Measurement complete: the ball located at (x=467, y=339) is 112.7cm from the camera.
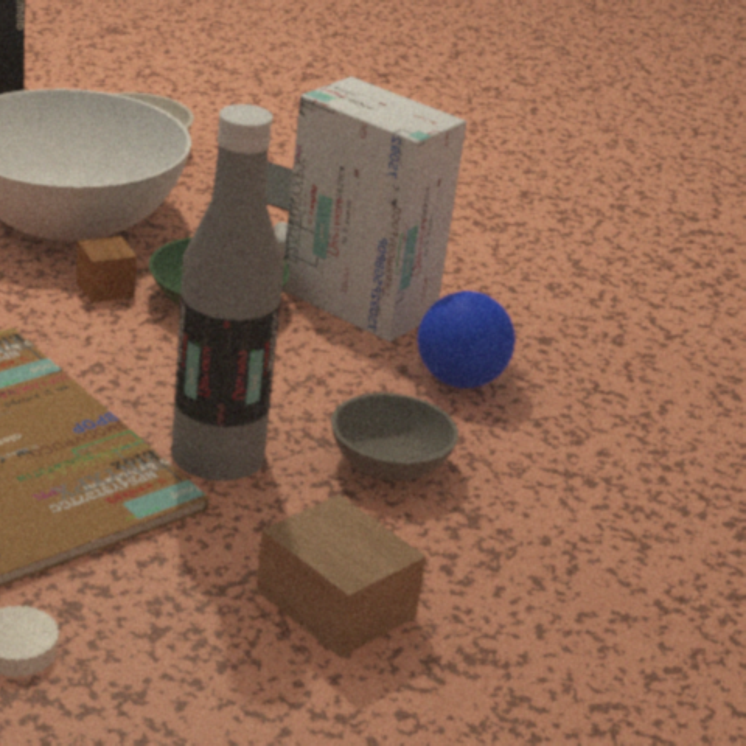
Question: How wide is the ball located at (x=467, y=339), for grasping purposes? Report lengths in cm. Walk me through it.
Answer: Depth = 112.7 cm (your figure)
Edges: (432, 373), (500, 305)
Apparent size = √((500 - 432)² + (373 - 305)²) = 96 px
Focal length ≈ 1670 px
Actual size = depth · apparent size / focal length = 112.7 · 96 / 1670 = 6.5 cm
